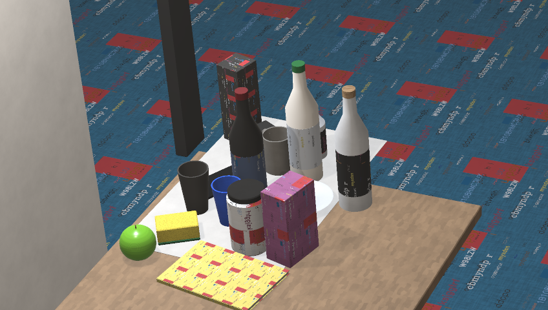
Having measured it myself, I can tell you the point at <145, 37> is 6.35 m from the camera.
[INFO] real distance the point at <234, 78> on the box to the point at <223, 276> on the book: 0.56 m.
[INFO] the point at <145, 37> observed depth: 6.35 m.
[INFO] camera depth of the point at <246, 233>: 3.8 m.
